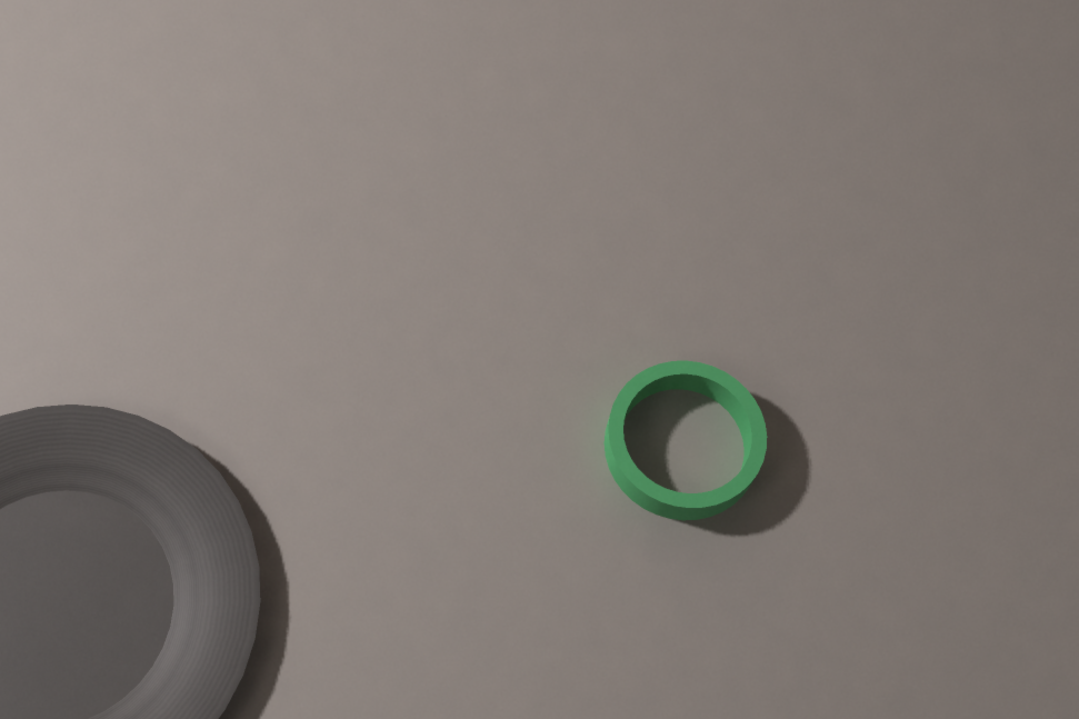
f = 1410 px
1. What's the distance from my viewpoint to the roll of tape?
862 mm
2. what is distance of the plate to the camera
823 mm
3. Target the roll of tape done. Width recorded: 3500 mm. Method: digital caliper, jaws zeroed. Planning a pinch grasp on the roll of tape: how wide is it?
About 92 mm, going by the photo. Is 3500 mm a typo?
